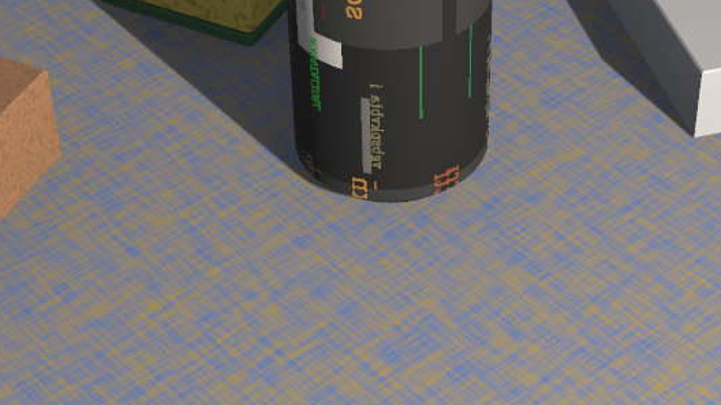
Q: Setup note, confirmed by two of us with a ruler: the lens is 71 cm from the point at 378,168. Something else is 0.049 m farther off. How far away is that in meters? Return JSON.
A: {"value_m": 0.759}
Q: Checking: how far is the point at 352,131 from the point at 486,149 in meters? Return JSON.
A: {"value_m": 0.064}
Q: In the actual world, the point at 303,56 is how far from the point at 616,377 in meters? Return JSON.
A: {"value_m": 0.158}
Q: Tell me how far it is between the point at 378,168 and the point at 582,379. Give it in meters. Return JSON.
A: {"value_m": 0.112}
